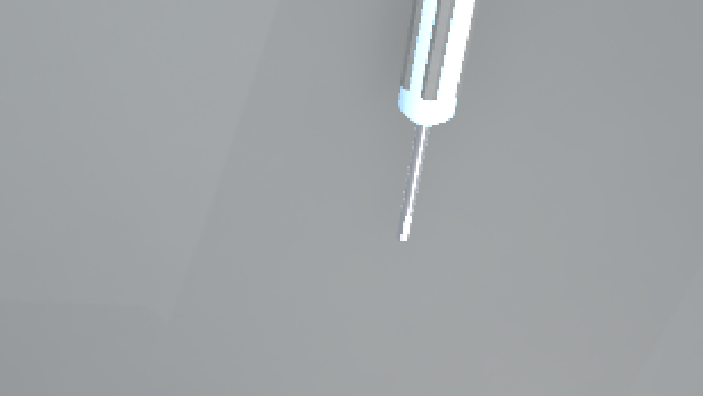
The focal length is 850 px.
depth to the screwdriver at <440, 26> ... 19.6 centimeters.
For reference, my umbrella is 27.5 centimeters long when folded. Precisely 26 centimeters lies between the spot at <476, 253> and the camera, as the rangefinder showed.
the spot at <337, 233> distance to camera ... 24 centimeters.
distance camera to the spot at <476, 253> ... 26 centimeters.
